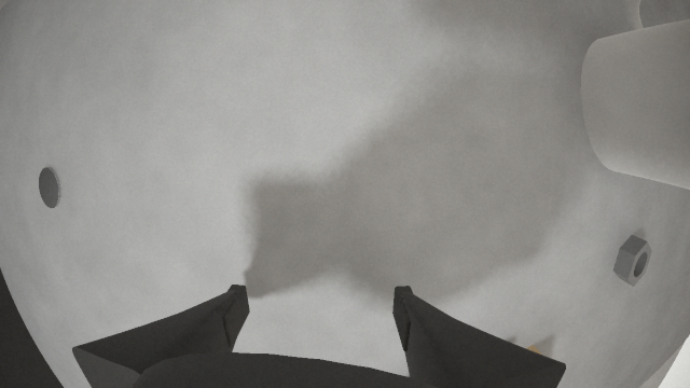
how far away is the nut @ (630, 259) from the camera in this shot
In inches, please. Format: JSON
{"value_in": 5.1}
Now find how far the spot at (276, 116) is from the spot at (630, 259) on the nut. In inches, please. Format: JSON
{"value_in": 9.7}
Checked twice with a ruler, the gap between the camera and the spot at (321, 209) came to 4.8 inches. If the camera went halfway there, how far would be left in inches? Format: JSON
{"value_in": 2.4}
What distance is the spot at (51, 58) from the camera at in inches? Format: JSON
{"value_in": 3.7}
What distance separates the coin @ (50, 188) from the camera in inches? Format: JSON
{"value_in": 4.3}
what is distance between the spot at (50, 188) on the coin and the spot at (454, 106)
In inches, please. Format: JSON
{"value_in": 9}
